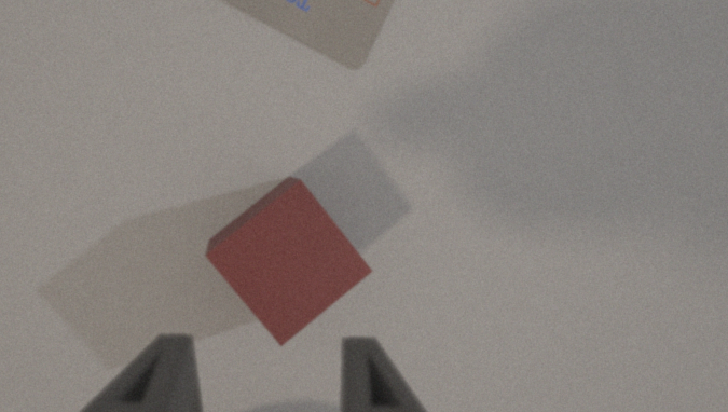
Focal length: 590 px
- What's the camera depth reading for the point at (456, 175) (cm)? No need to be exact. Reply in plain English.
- Roughly 22 cm from the viewpoint.
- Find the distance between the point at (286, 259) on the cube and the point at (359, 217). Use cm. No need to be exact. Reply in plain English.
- roughly 5 cm
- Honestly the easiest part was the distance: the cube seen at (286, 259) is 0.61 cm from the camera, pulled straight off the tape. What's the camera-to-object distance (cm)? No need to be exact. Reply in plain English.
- It looks closer to 17 cm, so I'd double-check that 0.61 cm.
